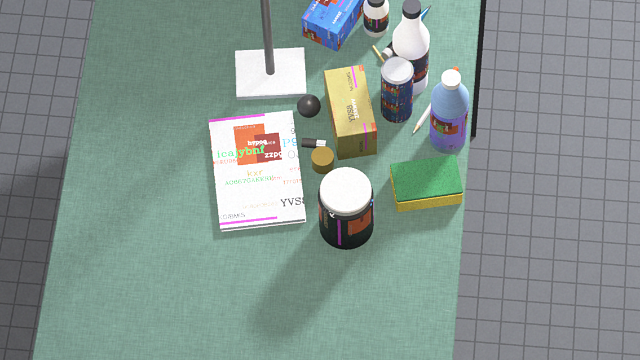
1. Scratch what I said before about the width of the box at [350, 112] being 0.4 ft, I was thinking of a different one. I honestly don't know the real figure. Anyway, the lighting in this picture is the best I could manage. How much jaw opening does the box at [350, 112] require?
about 0.2 ft
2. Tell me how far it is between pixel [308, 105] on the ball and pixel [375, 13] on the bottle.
about 0.6 ft
